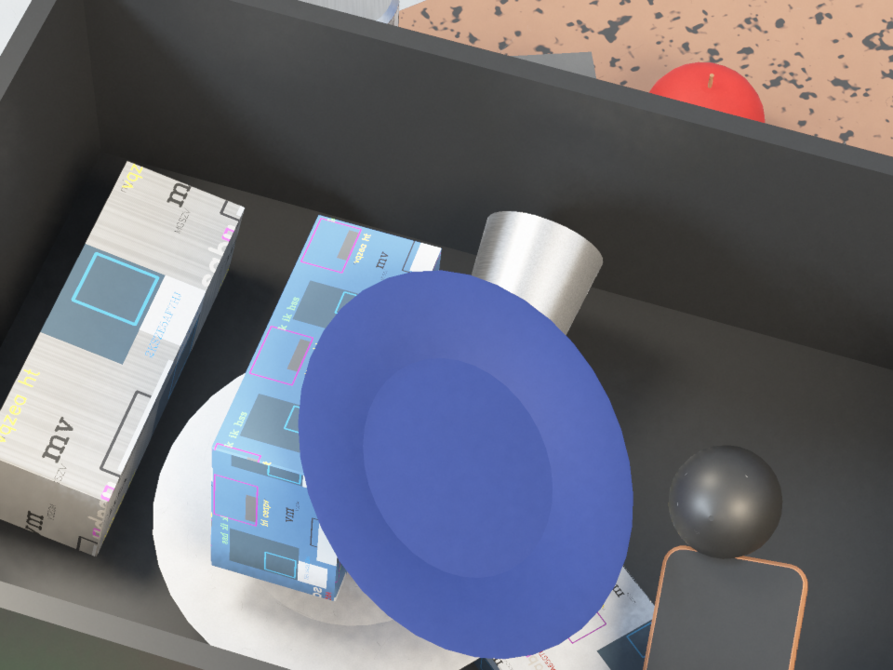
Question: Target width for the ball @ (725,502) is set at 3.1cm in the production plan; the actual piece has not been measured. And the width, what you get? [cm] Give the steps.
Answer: Depth ≈ 121.5 cm
Edges: (685, 462), (765, 541)
Apparent size = √((765 - 685)² + (541 - 462)²) = 112 px
Focal length ≈ 2460 px
Physical size = depth · apparent size / focal length = 121.5 · 112 / 2460 = 5.5 cm
